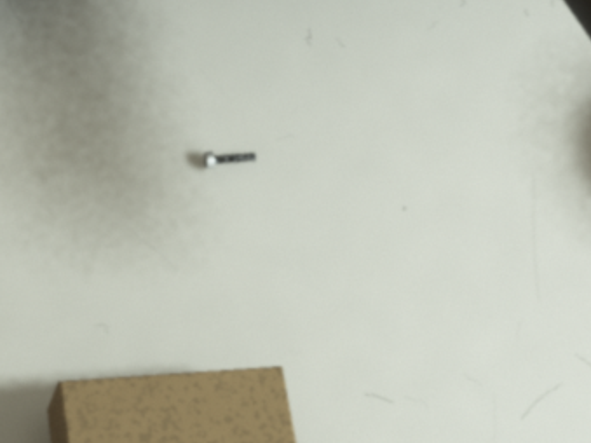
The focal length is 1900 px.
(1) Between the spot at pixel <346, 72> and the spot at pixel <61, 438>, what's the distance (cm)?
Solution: 17.1 cm
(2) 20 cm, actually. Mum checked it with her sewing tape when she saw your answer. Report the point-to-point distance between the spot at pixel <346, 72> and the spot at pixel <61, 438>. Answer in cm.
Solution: 20 cm
